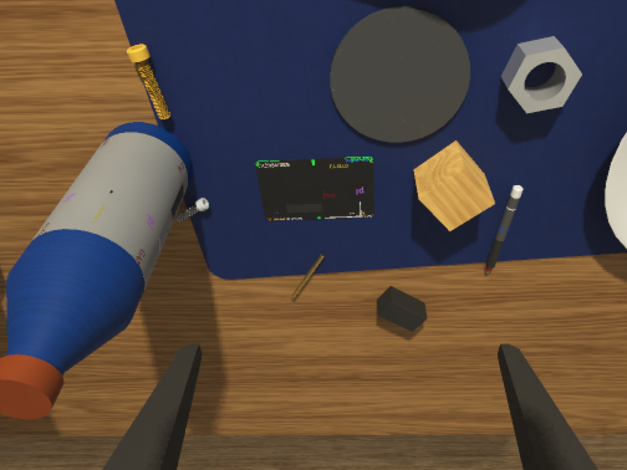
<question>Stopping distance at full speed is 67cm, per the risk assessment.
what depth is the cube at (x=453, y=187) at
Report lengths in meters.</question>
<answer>around 0.353 metres</answer>
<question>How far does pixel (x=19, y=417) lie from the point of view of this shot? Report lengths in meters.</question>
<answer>around 0.252 metres</answer>
